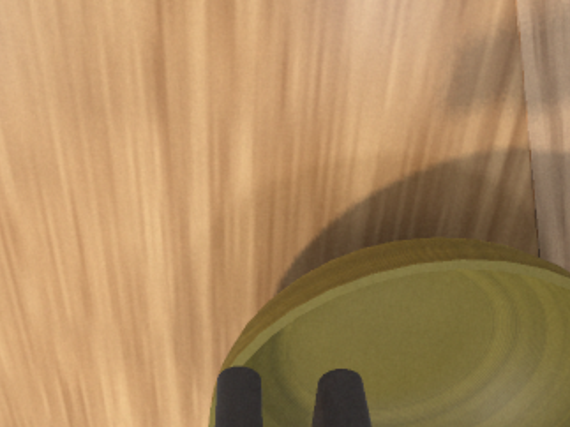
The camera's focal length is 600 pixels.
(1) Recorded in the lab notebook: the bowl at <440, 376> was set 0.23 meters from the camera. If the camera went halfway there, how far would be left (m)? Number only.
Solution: 0.115
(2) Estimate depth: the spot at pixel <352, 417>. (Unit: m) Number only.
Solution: 0.093
